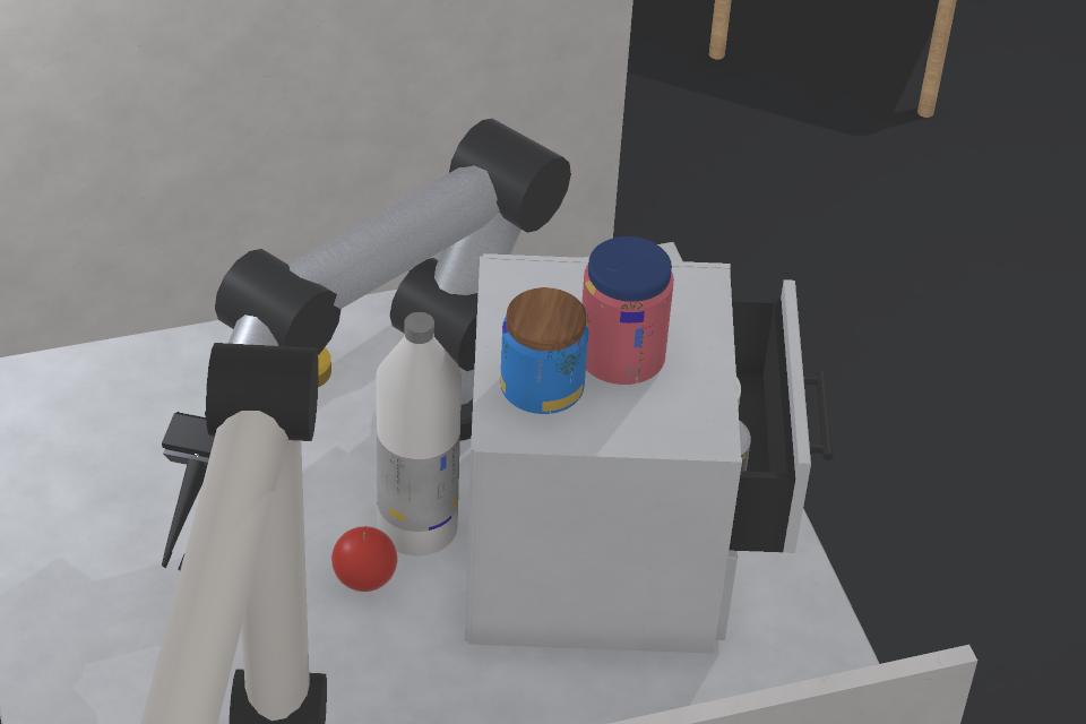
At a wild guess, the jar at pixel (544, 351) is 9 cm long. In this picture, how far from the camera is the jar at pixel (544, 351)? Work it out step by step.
Physical span: about 12.2 cm
Edges: (540, 413), (548, 288)
Span in pixels = sqrt((548 - 540)^2 + (413 - 288)^2) = 125 px
Focal length: about 2430 px
Distance = focal length * physical span / span in pixels = 2430 * 12.2 / 125 = 237.2 cm
